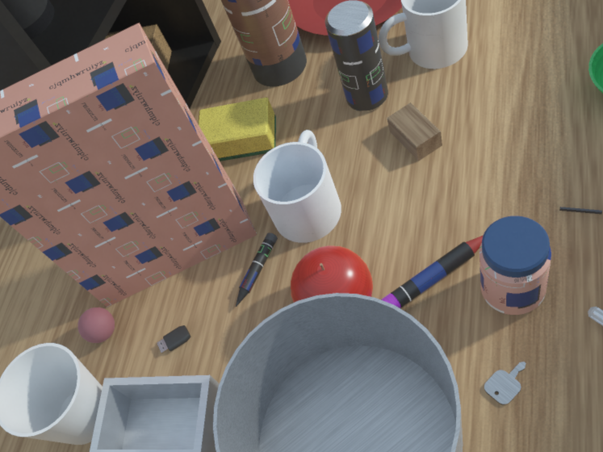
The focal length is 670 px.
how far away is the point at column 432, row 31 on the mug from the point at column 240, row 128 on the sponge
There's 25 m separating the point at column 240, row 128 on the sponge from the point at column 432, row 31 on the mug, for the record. Roughly 25.4 cm. The 25 m figure must have the wrong number or unit.
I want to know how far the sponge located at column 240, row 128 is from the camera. 81.3 cm
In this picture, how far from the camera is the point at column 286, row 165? 75.3 cm
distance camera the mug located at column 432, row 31 78.5 cm
